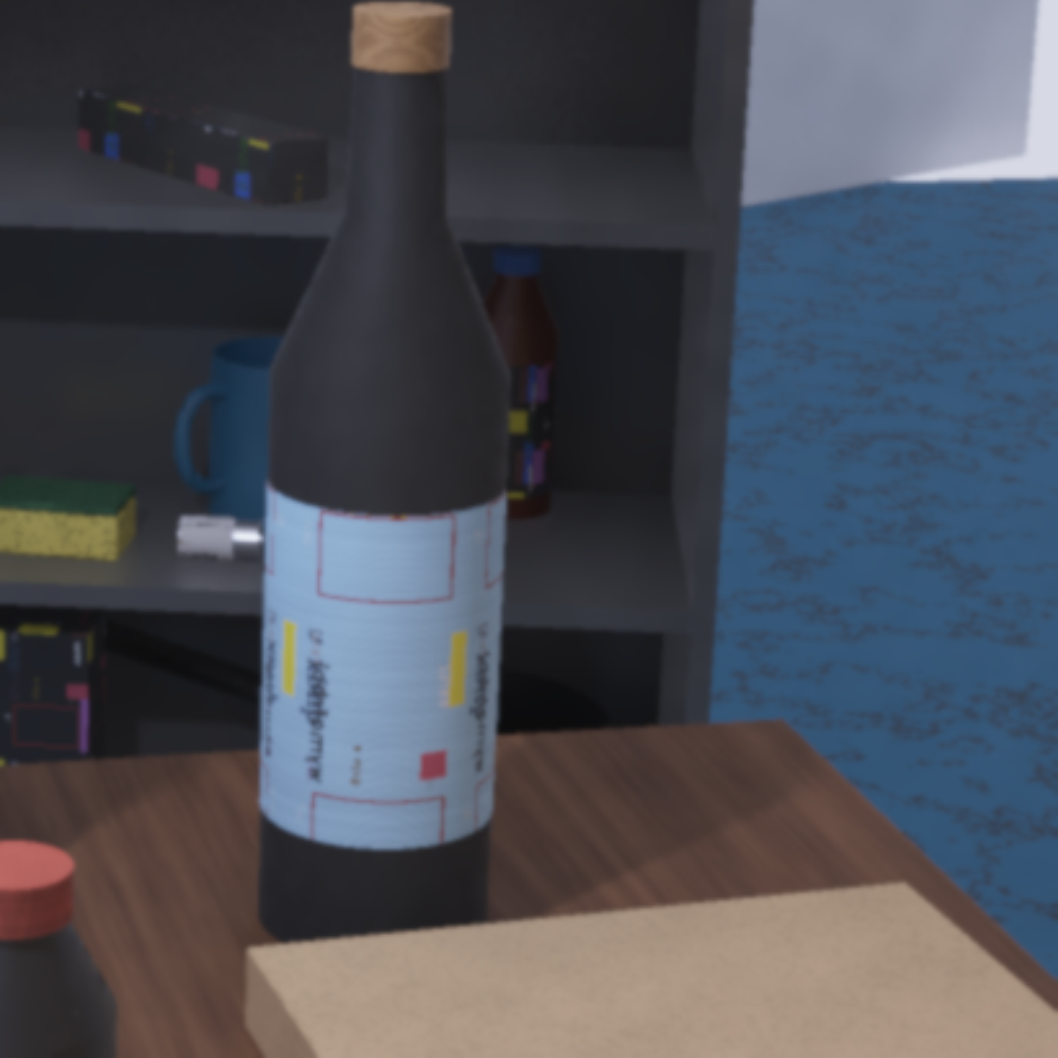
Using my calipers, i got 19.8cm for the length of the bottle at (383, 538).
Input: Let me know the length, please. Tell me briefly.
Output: 19.8cm.
